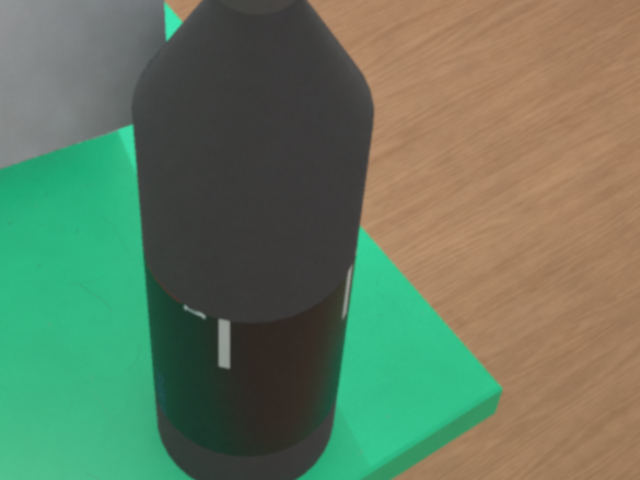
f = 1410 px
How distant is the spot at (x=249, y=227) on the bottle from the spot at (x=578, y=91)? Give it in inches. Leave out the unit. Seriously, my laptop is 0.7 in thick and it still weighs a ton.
57.9
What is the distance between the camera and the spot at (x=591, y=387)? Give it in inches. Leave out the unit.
64.6
